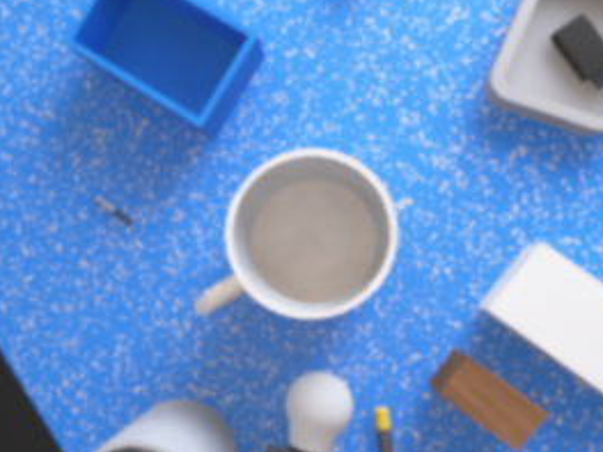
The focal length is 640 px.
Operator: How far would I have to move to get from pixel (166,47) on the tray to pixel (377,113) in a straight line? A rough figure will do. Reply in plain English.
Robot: Around 0.15 metres.
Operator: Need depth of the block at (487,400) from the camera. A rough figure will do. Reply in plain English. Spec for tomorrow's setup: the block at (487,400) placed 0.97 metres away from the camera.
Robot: Approximately 0.38 metres.
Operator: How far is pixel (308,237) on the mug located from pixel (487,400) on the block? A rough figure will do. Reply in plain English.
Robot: roughly 0.14 metres
